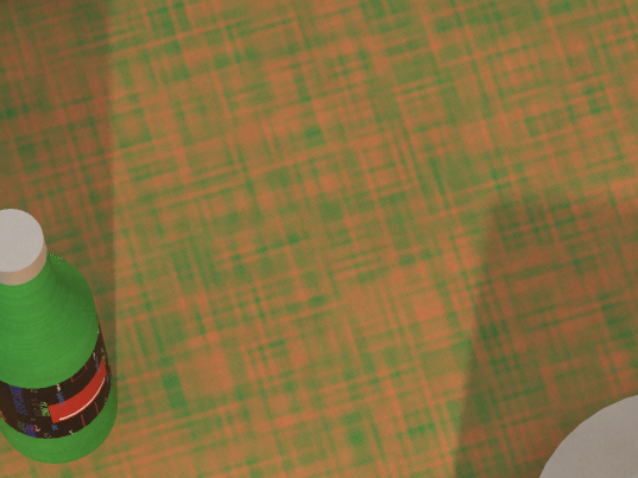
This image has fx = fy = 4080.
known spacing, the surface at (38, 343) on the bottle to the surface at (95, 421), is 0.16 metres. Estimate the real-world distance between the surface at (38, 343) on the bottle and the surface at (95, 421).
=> I get 0.16 metres.
